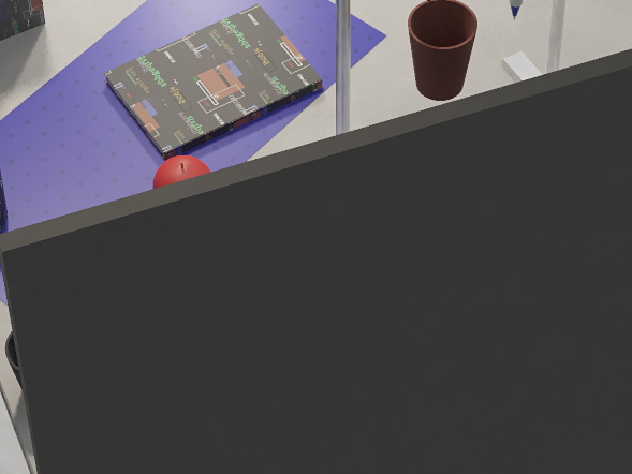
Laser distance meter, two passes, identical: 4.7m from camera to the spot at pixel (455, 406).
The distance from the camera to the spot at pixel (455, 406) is 4.7m.
